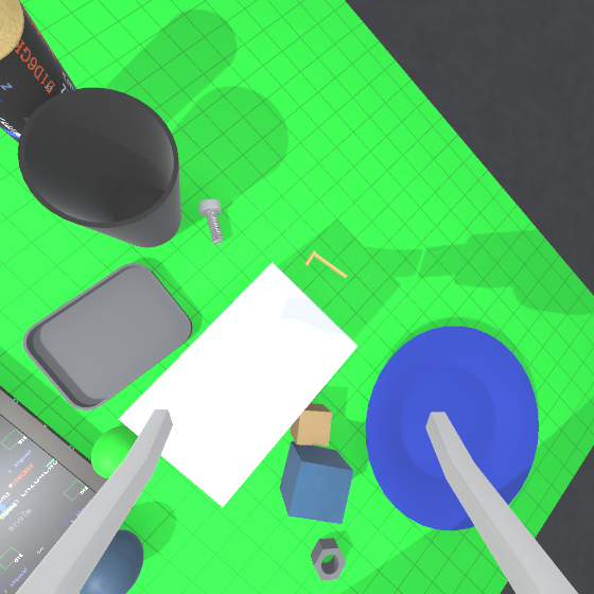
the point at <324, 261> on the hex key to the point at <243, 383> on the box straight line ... 15 cm
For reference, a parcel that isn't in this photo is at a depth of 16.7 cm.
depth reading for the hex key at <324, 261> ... 30.6 cm
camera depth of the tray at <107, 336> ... 26.1 cm
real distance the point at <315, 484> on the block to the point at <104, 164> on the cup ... 29.2 cm
